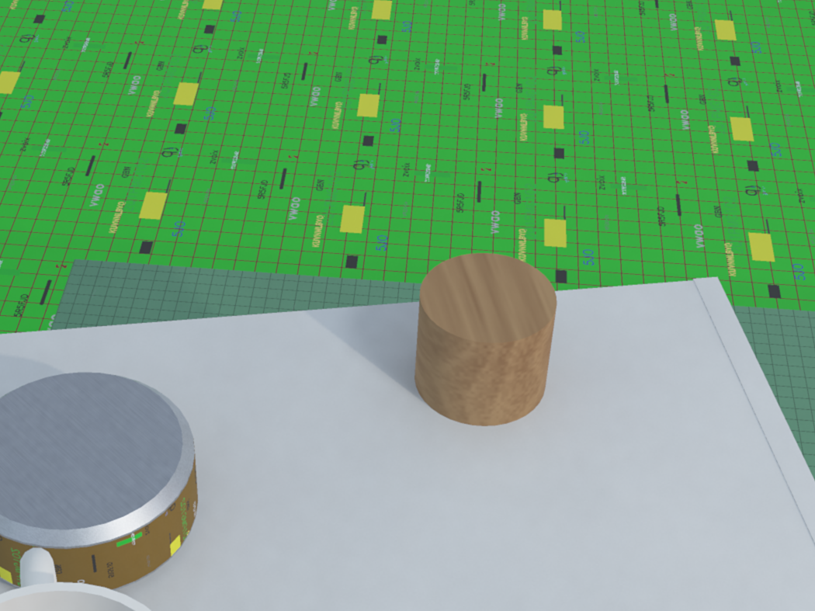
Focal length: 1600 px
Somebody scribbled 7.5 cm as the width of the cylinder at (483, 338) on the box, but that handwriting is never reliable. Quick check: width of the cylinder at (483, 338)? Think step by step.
Distance ~ 61.5 cm
Opposite edges: (417, 335), (551, 343)
Apparent size = sqrt((551 - 417)**2 + (343 - 335)**2) = 134 px
Physical size = distance * apparent size / focal length = 61.5 * 134 / 1600 = 5.2 cm
